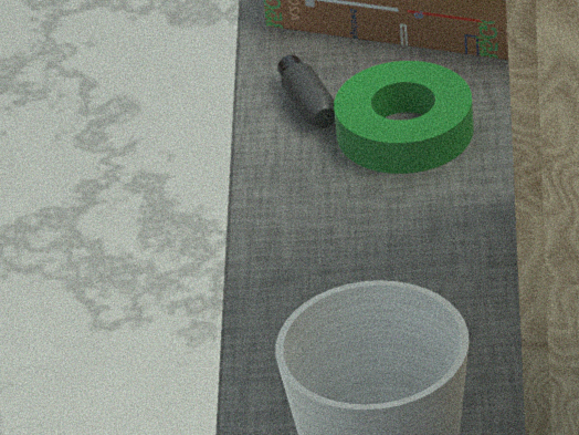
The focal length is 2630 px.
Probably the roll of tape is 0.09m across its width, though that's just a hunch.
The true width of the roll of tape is 0.07m.
